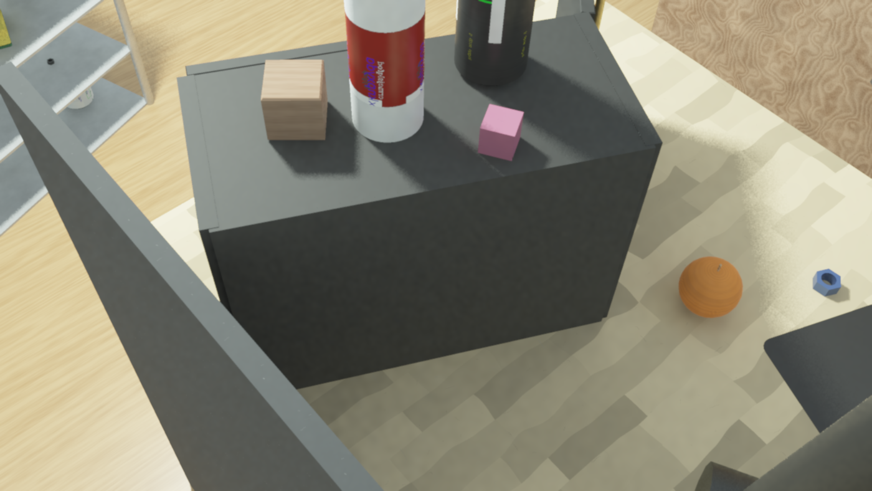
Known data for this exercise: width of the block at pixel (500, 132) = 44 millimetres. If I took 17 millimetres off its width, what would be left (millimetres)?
It works out to 27 millimetres.
